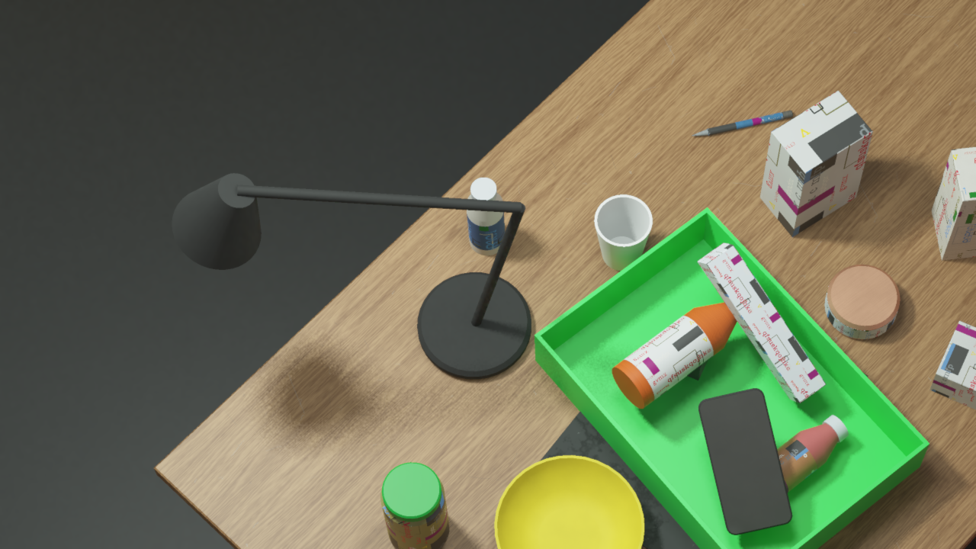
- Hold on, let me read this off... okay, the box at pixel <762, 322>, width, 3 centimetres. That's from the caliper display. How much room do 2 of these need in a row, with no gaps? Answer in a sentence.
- Going by the figure you gave, it's 6 centimetres.
